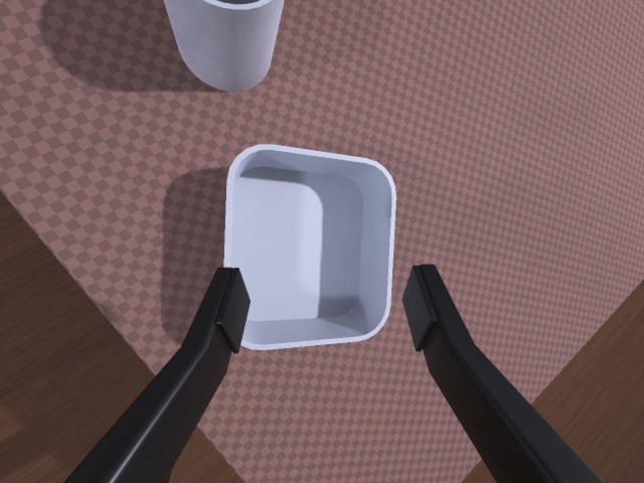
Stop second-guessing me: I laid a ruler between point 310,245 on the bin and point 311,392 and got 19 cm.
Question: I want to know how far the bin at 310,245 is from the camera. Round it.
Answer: Approximately 33 cm

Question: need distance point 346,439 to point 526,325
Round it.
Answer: Approximately 36 cm

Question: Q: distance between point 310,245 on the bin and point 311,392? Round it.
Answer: 19 cm

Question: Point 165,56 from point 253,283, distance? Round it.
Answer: Approximately 26 cm

